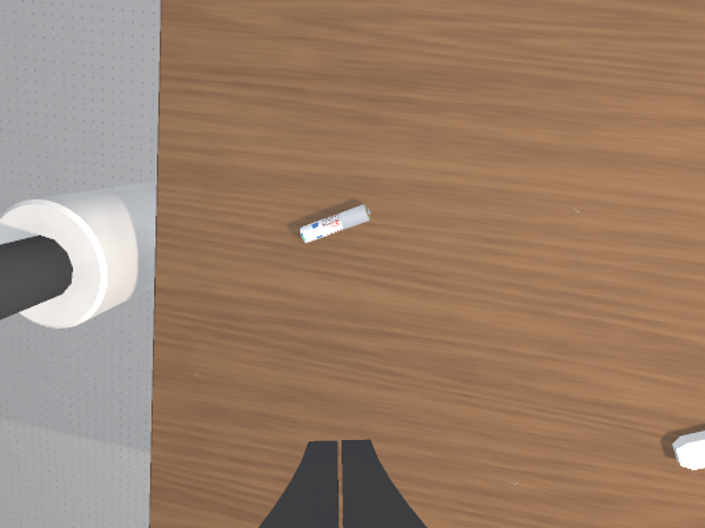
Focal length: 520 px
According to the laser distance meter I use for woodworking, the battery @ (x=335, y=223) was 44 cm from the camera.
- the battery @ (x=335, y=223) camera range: 44 cm
